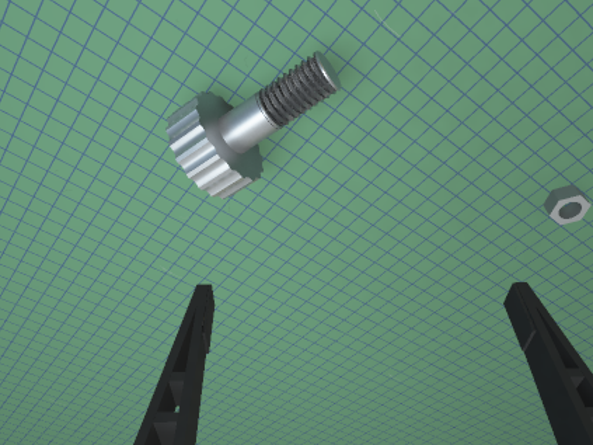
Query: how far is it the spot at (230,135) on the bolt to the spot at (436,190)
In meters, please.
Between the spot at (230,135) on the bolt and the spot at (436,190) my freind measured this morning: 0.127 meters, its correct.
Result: 0.127 meters
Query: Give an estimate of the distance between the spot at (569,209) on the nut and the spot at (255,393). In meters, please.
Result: 0.279 meters
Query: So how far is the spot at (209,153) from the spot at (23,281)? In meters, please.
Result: 0.2 meters
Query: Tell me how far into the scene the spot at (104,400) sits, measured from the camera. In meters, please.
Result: 0.439 meters
